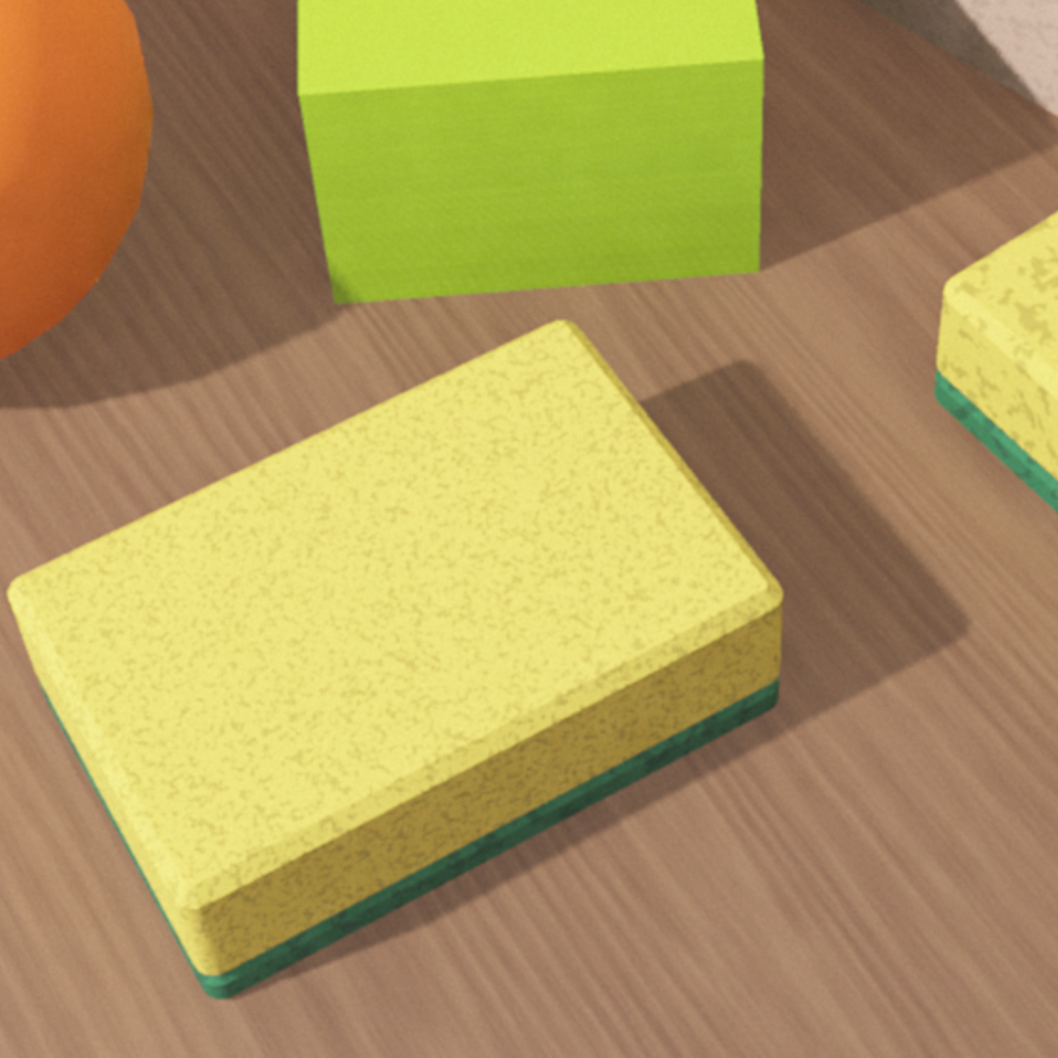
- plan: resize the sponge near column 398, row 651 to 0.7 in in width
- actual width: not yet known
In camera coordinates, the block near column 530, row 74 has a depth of 14.9 in.
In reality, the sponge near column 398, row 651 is 2.4 in wide.
